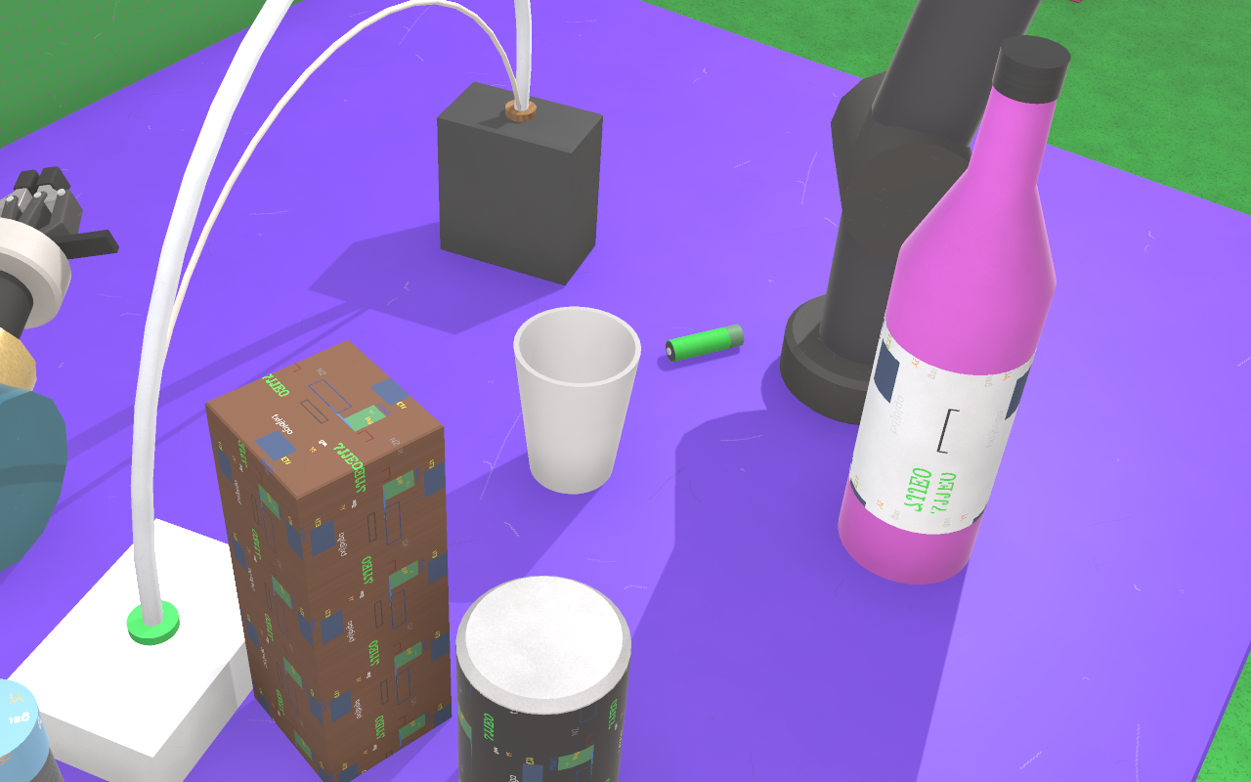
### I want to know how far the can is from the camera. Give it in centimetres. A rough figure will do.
59 centimetres

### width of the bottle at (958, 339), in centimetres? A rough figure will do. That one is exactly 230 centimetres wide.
That 230 centimetres doesn't fit this picture. I'd estimate 7 centimetres.

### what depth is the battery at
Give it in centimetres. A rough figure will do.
92 centimetres

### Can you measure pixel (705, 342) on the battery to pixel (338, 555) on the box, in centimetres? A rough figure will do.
39 centimetres

